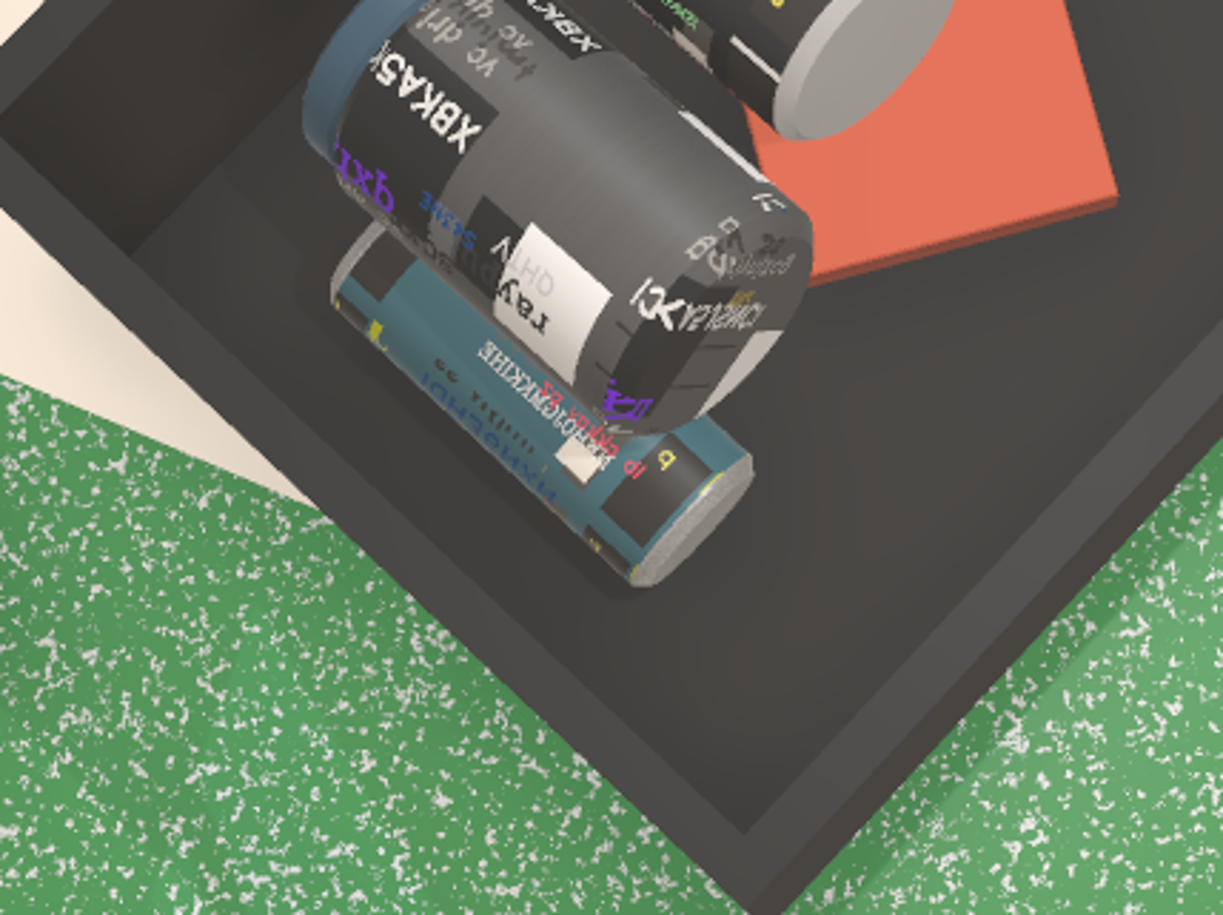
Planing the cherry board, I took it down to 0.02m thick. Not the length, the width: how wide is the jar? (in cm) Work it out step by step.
Distance from the camera ≈ 131.8 cm
Endpoints: (459, 296), (648, 79)
Size in the image = √((648 - 459)² + (296 - 79)²) = 288 px
Focal length ≈ 4590 px
Real size = distance from the camera · size in the image / focal length = 131.8 · 288 / 4590 = 8.3 cm
